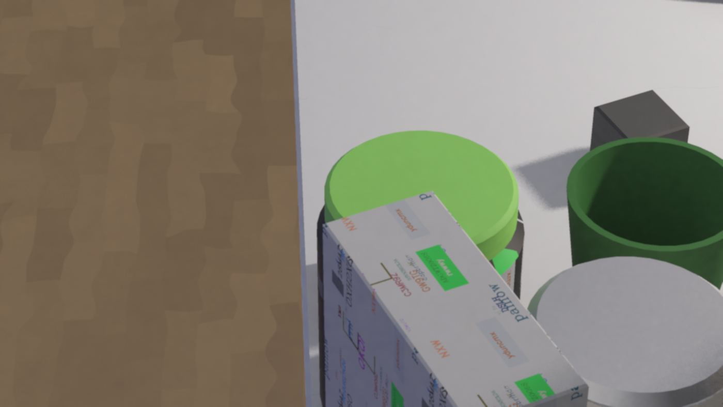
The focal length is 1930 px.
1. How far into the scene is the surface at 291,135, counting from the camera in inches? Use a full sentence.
The surface at 291,135 is at a depth of 82.1 in.
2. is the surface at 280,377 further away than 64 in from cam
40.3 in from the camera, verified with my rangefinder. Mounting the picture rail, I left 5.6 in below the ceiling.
Nope.
